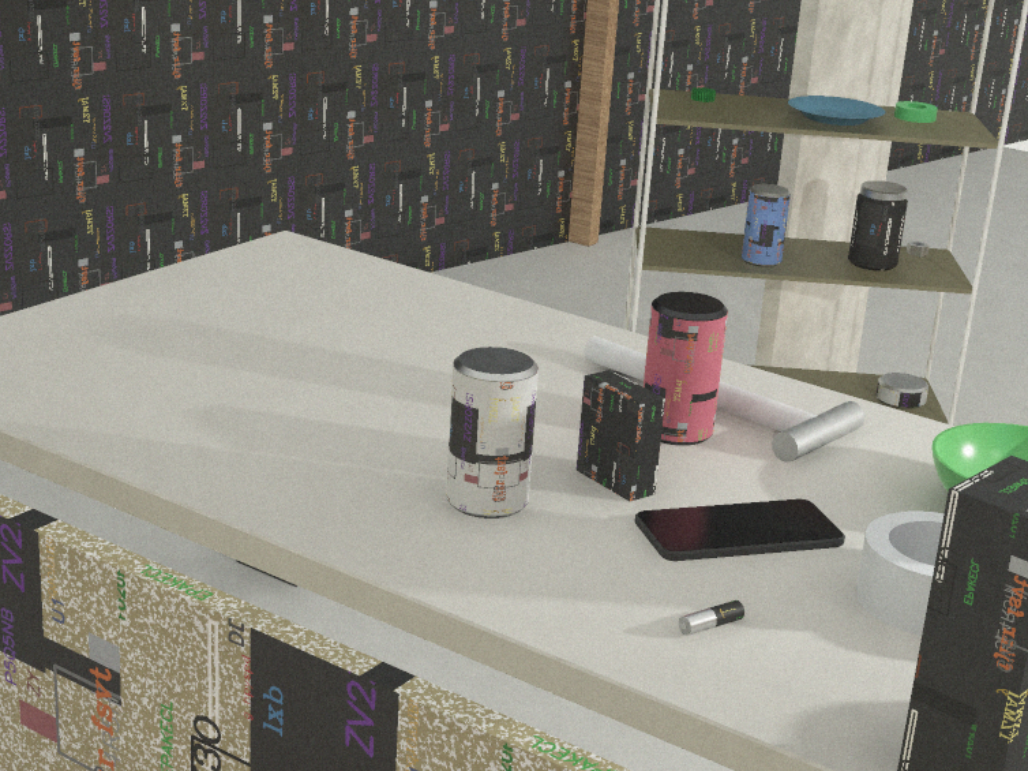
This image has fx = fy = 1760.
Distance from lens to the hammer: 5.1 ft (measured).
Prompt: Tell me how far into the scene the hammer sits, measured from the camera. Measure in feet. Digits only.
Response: 5.1

